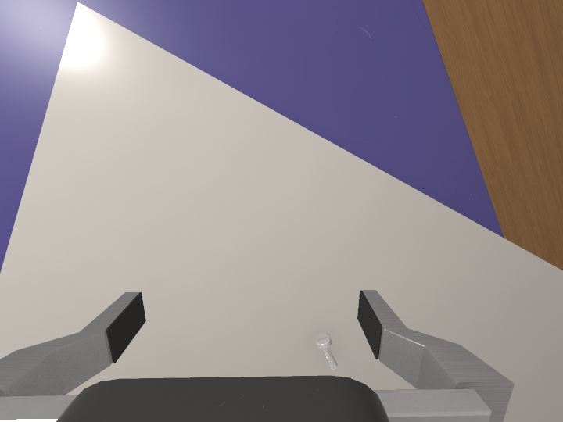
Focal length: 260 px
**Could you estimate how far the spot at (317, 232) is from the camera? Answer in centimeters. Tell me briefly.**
Estimated at 23.5 centimetres.

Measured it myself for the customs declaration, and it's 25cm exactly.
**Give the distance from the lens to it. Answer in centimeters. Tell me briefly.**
From what you told me, 25 centimetres.

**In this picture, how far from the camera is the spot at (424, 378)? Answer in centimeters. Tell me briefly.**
Depth: 7.6 centimetres.

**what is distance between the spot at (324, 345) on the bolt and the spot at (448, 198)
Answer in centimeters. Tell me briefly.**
I get 19.1 centimetres.

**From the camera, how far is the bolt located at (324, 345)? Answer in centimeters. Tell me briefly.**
26.5 centimetres from the camera.

